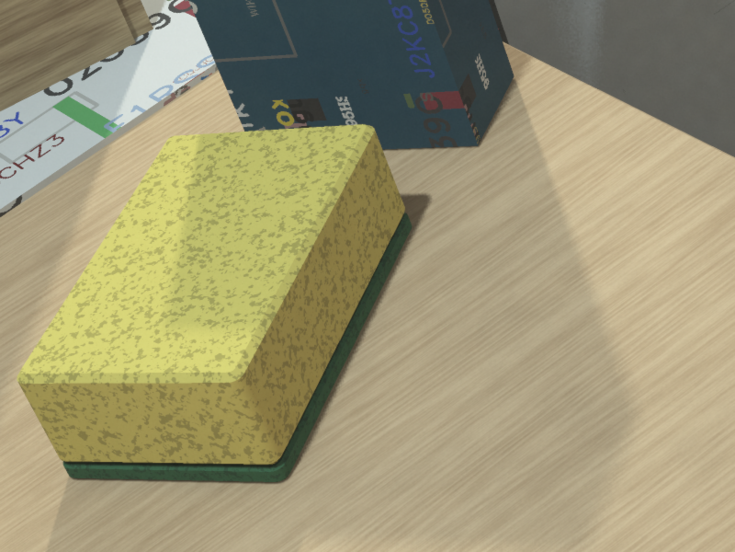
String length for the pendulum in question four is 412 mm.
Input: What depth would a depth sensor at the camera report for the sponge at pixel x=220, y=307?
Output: Seen from the camera, the sponge at pixel x=220, y=307 lies at a depth of 643 mm.
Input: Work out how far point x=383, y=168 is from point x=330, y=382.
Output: Going straight from point x=383, y=168 to point x=330, y=382 covers 74 mm.
